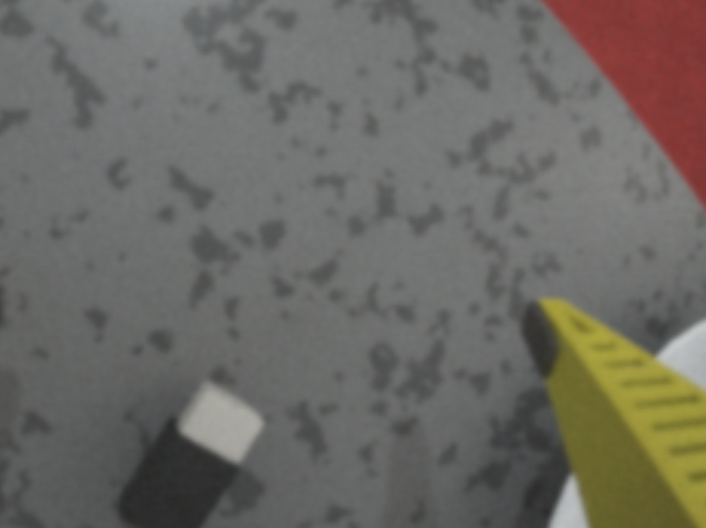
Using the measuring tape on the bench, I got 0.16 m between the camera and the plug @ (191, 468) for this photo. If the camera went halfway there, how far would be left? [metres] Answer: 0.08
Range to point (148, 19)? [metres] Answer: 0.165
